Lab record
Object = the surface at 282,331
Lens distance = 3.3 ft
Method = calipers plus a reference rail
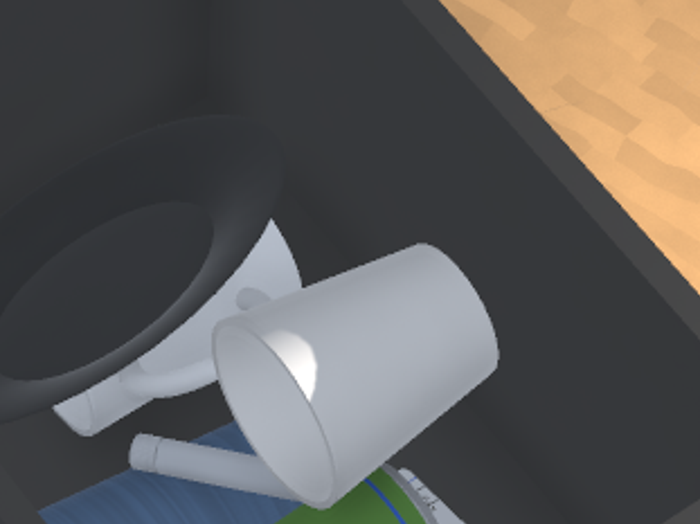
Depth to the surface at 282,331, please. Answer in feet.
3.3
